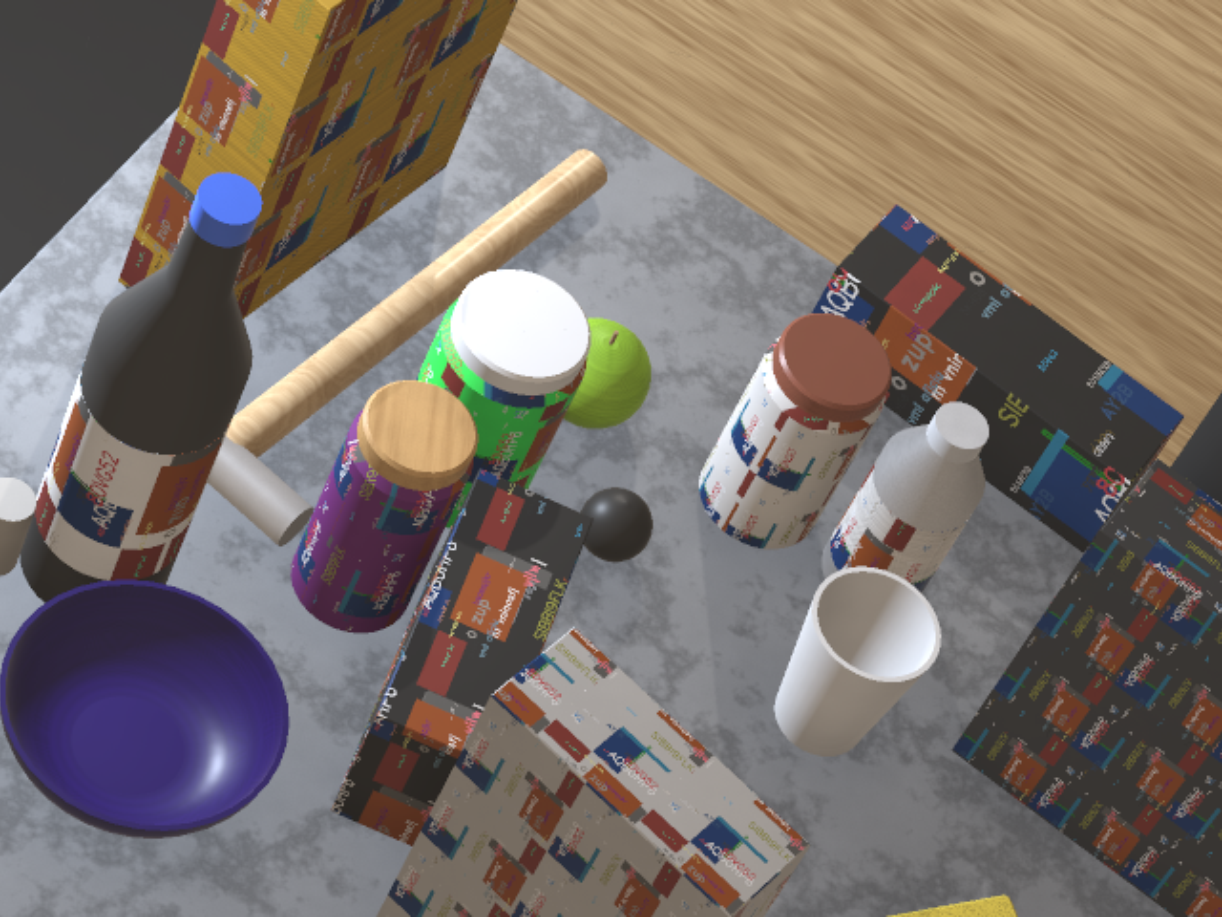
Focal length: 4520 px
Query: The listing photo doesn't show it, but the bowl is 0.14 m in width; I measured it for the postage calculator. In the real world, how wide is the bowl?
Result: 0.14 m
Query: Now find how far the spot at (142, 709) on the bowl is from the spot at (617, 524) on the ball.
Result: 0.28 m
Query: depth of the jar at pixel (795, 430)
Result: 2.35 m
